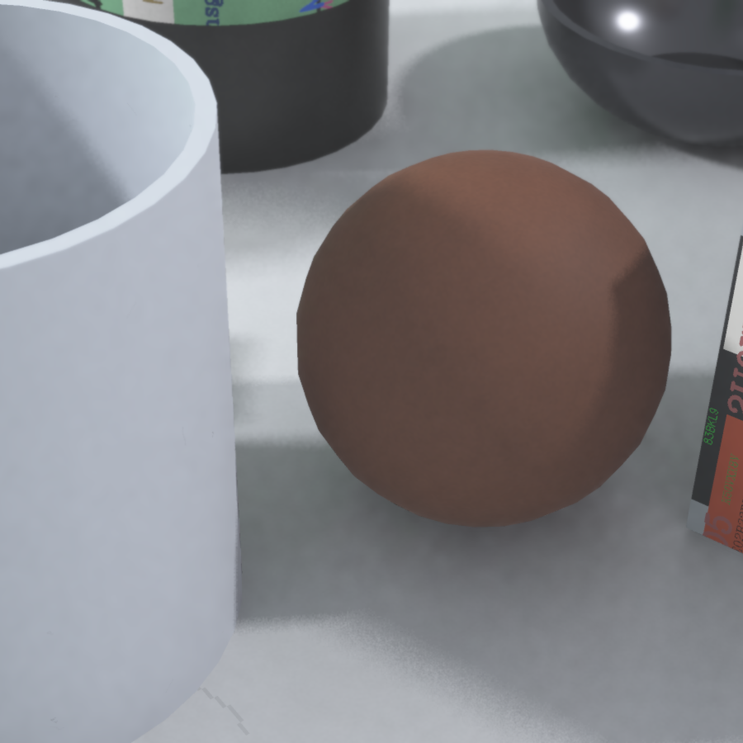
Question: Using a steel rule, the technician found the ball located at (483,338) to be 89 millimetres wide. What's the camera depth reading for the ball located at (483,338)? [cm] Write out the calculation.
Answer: Real span = 8.9 cm (from the question)
Edges: (310, 407), (657, 268)
Apparent span = √((657 - 310)² + (407 - 268)²) = 374 px
Focal length ≈ 1530 px
Distance from the camera = focal length · real span / apparent span = 1530 · 8.9 / 374 = 36.4 cm
